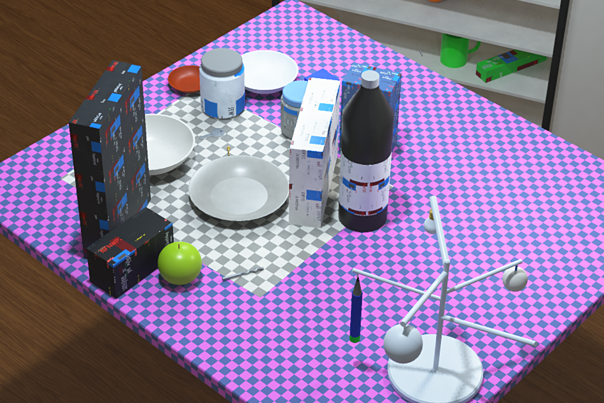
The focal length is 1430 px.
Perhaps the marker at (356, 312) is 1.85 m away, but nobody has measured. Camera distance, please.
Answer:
2.22 m
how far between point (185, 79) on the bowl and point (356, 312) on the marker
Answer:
0.84 m
